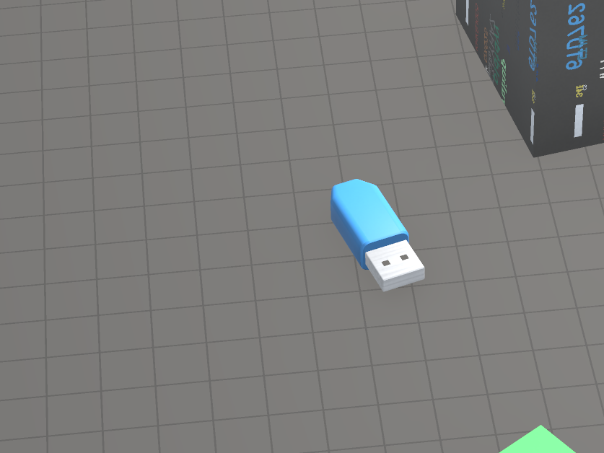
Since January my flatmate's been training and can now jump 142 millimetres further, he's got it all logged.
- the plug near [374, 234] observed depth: 617 millimetres
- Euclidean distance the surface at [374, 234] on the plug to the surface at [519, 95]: 67 millimetres
